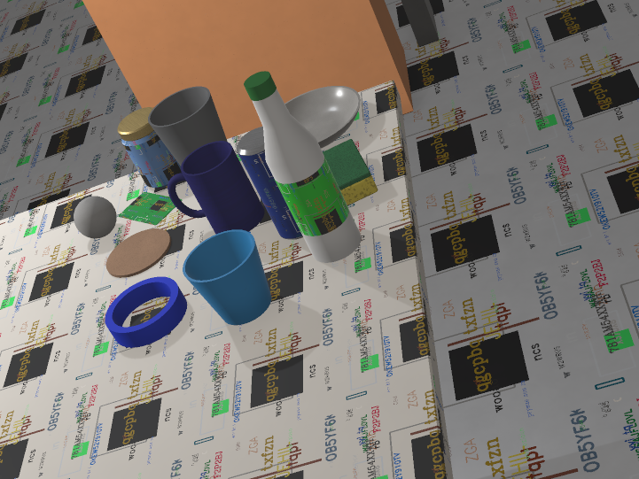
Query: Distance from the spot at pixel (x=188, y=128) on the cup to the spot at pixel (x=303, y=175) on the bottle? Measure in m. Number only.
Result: 0.3
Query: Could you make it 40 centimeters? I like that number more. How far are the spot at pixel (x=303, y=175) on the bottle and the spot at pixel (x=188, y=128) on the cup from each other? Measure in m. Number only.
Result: 0.3
